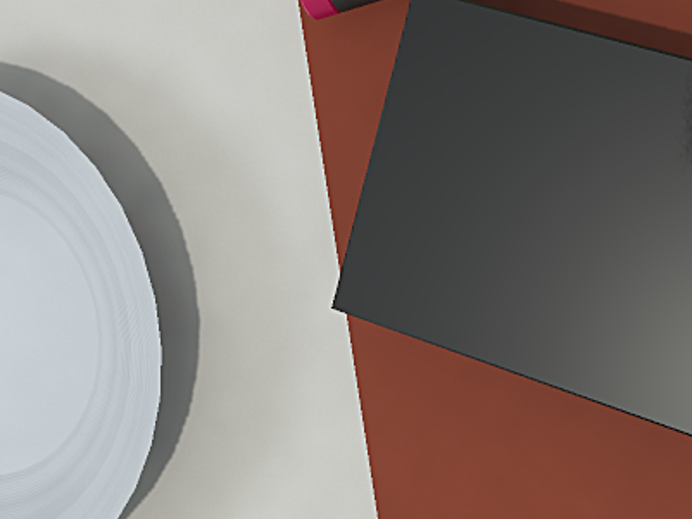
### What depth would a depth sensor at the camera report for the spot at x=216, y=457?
37.8 cm

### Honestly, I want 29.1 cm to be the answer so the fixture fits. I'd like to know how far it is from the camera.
37.8 cm

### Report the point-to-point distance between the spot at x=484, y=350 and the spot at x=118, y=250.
12.1 cm

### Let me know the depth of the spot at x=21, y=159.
38.2 cm

